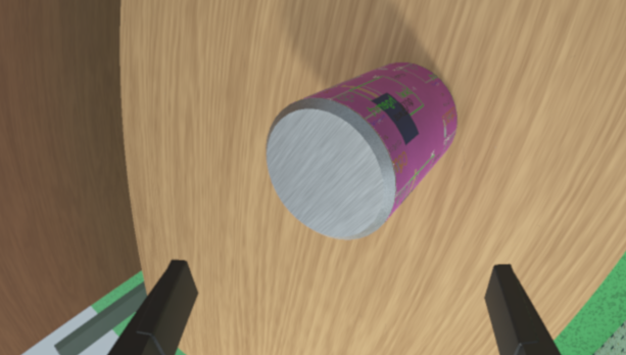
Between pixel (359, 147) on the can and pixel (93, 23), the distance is 0.552 metres.
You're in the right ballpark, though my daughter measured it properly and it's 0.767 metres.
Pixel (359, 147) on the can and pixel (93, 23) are 0.767 metres apart.
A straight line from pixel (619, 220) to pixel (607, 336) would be 1.818 metres long.
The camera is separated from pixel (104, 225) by 1.024 metres.
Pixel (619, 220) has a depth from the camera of 0.294 metres.
